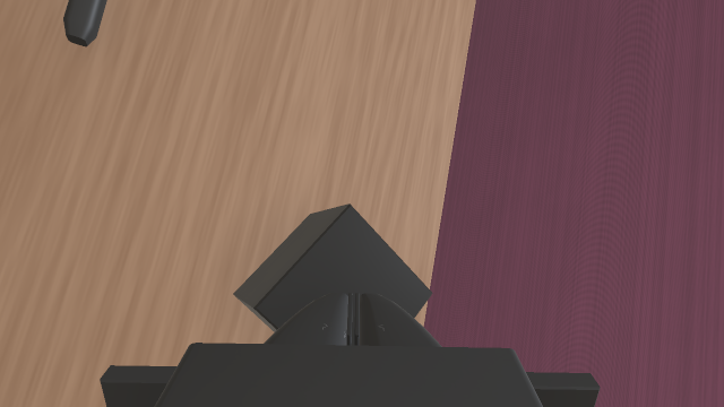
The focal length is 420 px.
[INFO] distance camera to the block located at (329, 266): 16.9 centimeters
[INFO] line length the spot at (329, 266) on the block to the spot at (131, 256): 9.4 centimeters
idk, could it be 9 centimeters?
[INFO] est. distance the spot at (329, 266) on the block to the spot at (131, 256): 9.4 centimeters
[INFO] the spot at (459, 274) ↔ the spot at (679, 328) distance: 26.2 centimeters
